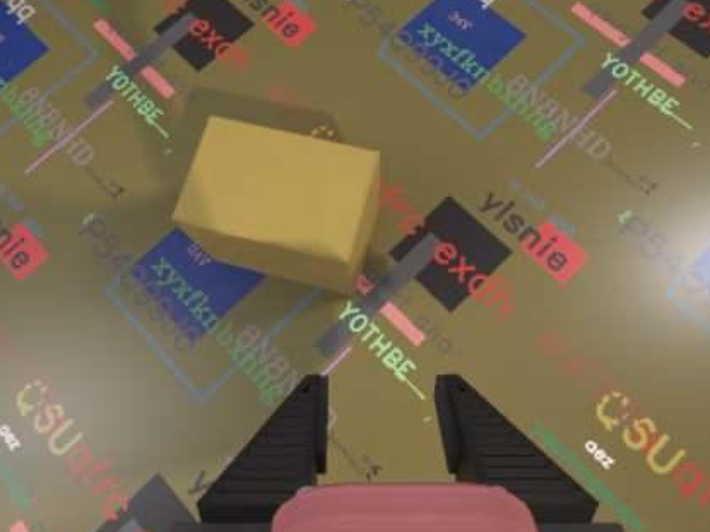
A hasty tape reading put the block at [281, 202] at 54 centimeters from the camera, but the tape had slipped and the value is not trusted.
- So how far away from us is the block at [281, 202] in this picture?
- 19.2 centimeters.
